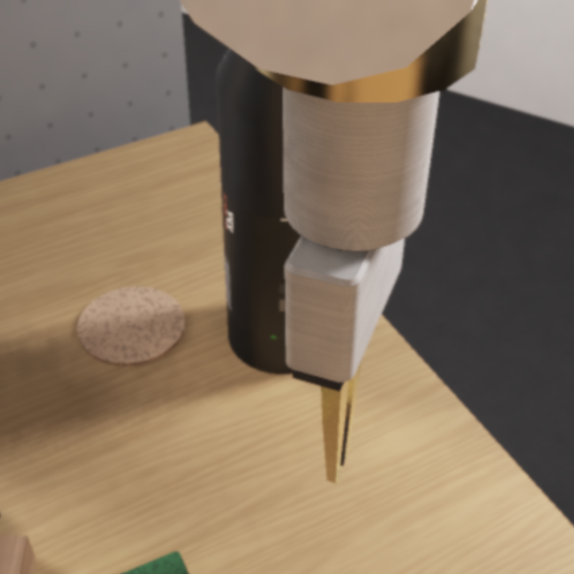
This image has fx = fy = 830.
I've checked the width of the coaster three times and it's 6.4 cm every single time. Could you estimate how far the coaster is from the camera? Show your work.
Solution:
Actual span = 6.4 cm (given)
Edge pixels: (78, 326), (183, 326)
Apparent span = 183 - 78 = 105 px
Distance from the camera = focal length * actual span / apparent span = 830 * 6.4 / 105 = 50.6 cm
